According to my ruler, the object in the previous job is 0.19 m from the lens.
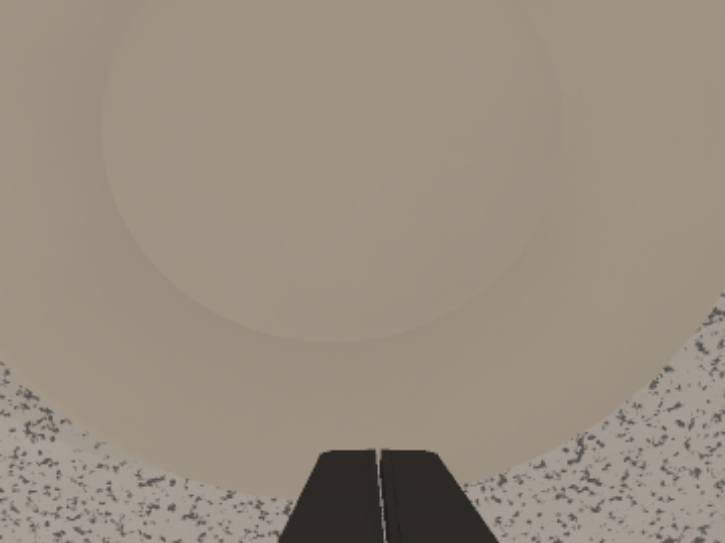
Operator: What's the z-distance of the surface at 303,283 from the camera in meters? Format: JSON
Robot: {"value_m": 0.198}
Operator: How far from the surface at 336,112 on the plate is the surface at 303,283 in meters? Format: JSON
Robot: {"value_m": 0.036}
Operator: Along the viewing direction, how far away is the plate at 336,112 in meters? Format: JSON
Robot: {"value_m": 0.181}
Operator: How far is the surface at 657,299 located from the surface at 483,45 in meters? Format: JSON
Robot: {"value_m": 0.057}
